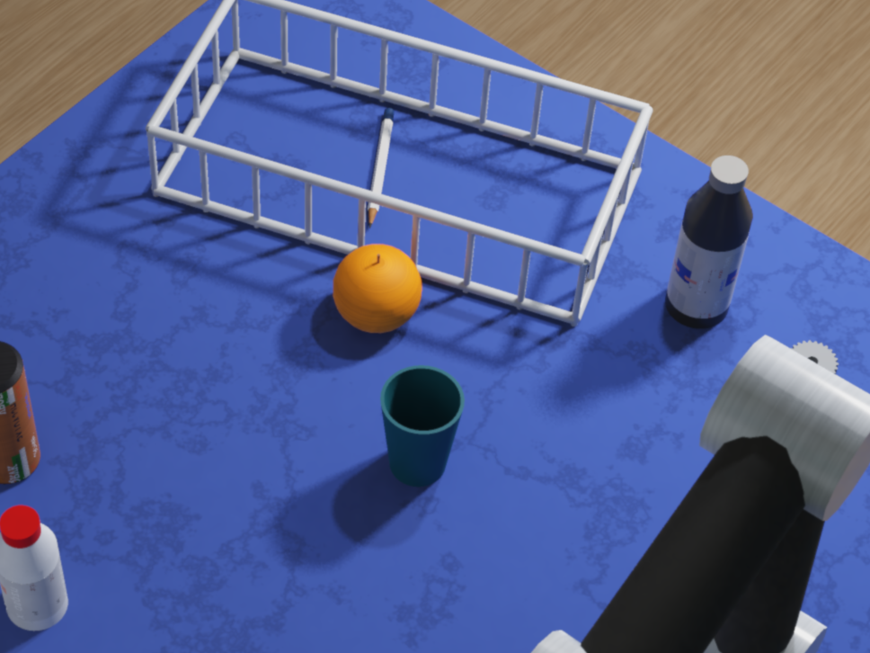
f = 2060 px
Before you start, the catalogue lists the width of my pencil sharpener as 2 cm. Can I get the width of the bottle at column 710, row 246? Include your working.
Distance ≈ 171.8 cm
Edge pixels: (679, 233), (744, 249)
Span in pixels = √((744 − 679)² + (249 − 233)²) = 67 px
True span = distance × span in pixels / focal length = 171.8 × 67 / 2060 = 5.6 cm
